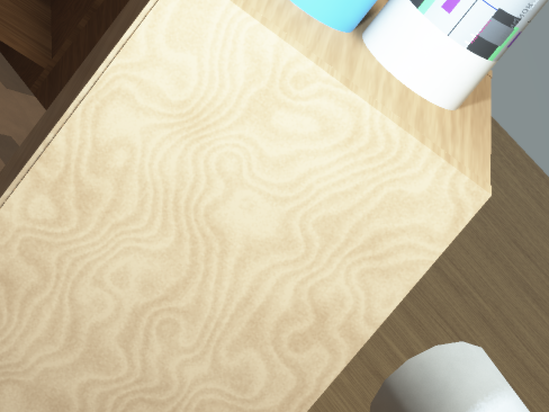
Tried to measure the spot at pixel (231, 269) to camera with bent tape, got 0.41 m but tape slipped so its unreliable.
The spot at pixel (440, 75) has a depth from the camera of 1.49 m.
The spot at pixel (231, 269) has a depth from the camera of 1.45 m.
